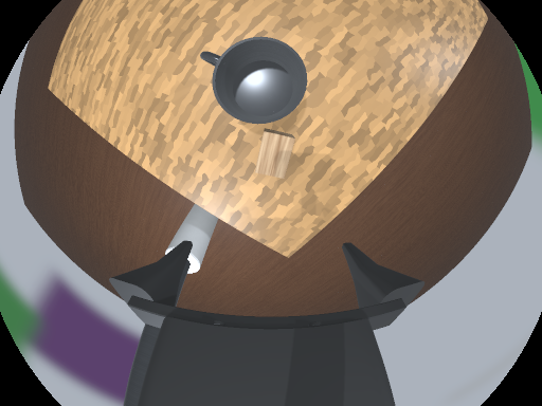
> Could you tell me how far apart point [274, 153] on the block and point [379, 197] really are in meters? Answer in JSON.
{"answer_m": 1.482}
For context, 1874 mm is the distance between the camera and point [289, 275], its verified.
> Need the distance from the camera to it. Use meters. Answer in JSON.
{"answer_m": 1.874}
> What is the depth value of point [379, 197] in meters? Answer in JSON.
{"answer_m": 1.386}
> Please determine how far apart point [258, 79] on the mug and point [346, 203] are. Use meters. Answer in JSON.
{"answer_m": 0.255}
